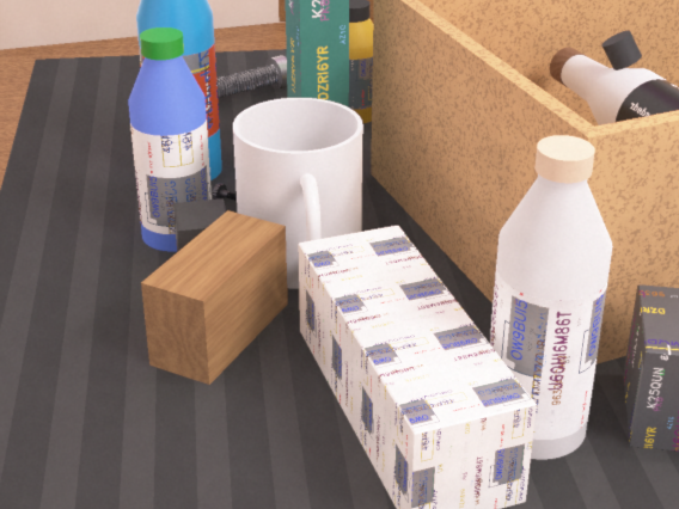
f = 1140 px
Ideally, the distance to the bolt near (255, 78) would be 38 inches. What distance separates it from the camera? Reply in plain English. Its depth is about 43 inches.
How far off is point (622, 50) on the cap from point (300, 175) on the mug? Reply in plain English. Estimated: 10.8 inches.
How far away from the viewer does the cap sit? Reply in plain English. Roughly 34 inches from the viewpoint.
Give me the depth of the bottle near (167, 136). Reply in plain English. 31.8 inches or so.
